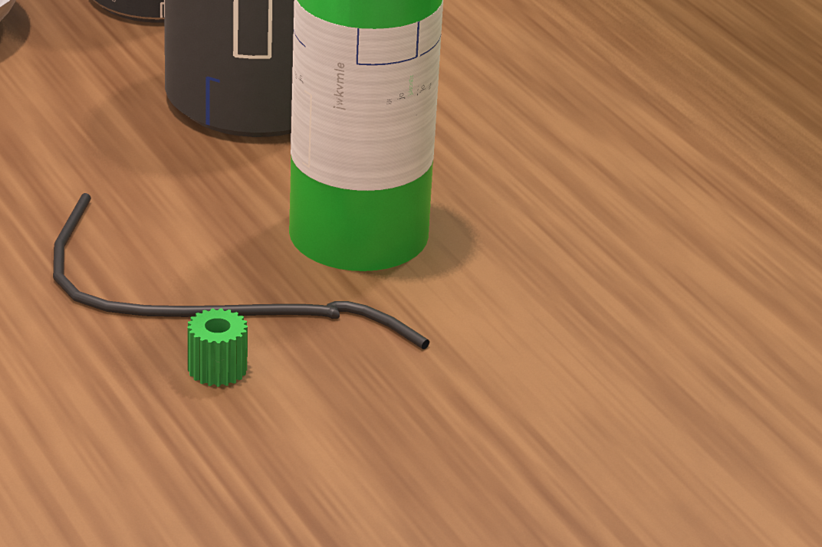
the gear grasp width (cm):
2.3
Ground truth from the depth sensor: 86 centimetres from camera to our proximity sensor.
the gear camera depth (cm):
96.5
